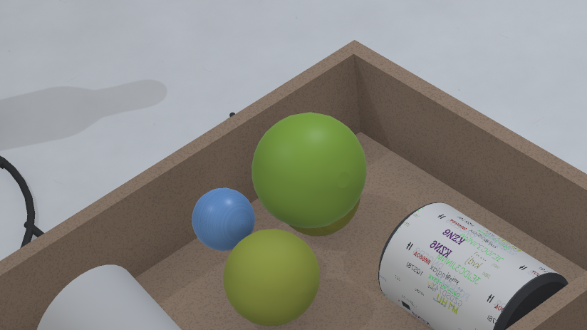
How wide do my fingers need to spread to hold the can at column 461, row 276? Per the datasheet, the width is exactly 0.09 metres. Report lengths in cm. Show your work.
True span ≈ 9.0 cm (as stated)
There's nothing to calculate: the width is 9.0 cm.
